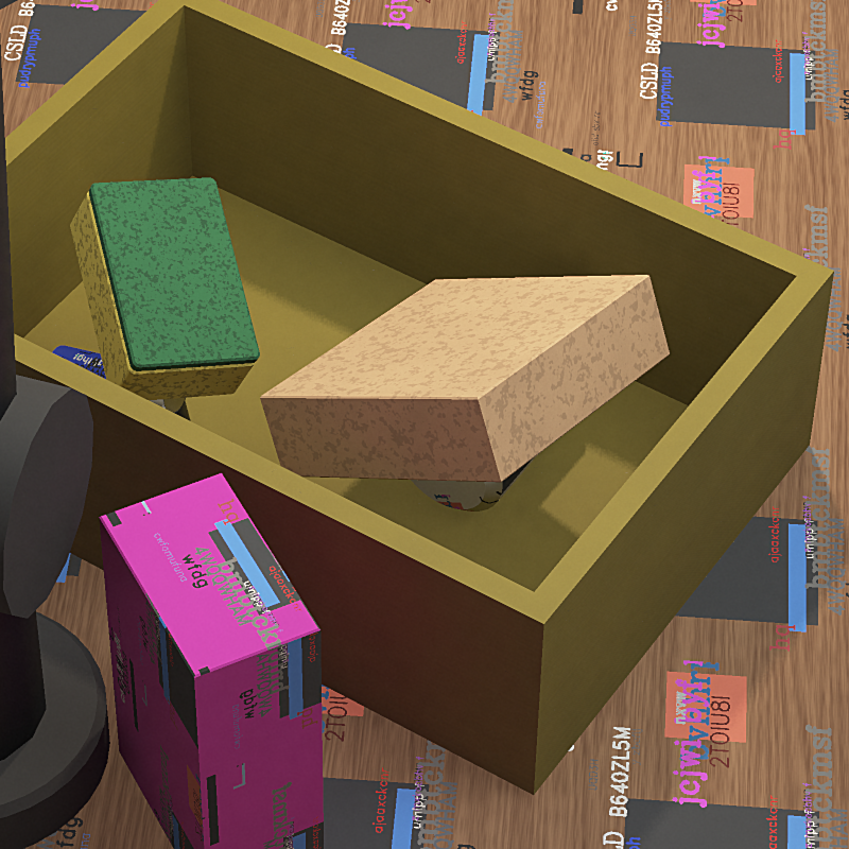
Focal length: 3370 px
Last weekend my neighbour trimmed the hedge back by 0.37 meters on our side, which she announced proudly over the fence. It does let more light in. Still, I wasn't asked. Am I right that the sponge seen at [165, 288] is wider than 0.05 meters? yes
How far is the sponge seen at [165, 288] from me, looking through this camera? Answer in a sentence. The camera depth at the sponge seen at [165, 288] is 1.59 meters.
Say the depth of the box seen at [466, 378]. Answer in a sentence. Relative to the camera, the box seen at [466, 378] sits at a depth of 1.49 meters.
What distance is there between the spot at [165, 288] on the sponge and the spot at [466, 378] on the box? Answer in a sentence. From the spot at [165, 288] on the sponge to the spot at [466, 378] on the box it is 0.18 meters.
